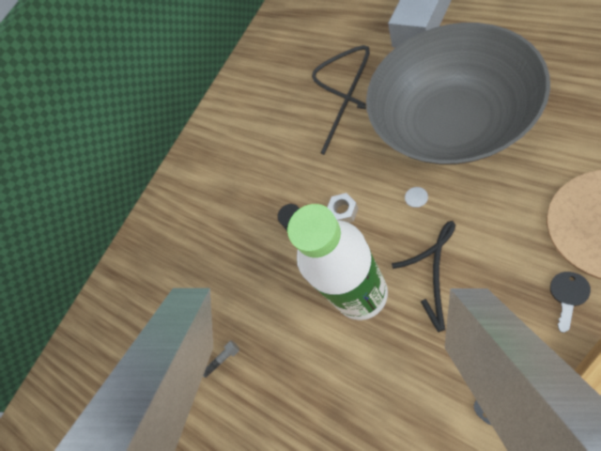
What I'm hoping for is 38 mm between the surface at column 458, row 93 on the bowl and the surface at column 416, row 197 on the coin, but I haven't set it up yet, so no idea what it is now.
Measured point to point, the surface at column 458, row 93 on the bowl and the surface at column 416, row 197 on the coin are 122 mm apart.
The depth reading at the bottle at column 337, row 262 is 268 mm.
